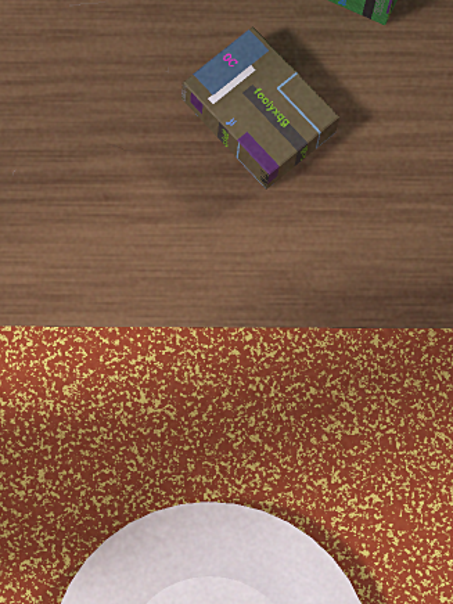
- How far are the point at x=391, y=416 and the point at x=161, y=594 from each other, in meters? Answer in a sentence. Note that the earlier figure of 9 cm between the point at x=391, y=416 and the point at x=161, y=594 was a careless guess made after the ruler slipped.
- The direct distance between the point at x=391, y=416 and the point at x=161, y=594 works out to 0.142 m.
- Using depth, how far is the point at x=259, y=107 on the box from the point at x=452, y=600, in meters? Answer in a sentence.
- As the crow flies, the point at x=259, y=107 on the box to the point at x=452, y=600 is 0.257 m.
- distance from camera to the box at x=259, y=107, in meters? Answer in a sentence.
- Along the camera's viewing axis, the box at x=259, y=107 is 1.105 m out.
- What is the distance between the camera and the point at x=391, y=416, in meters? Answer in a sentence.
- The distance between the lens and the point at x=391, y=416 is 1.086 m.
